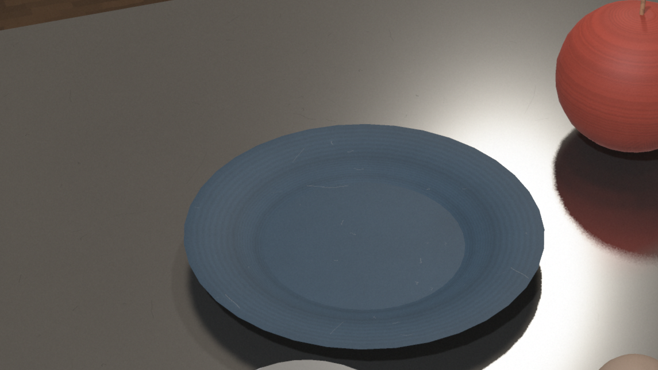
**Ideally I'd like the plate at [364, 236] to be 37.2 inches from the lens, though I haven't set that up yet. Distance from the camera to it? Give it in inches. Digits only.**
31.7

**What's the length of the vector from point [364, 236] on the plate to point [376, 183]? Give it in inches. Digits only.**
1.7

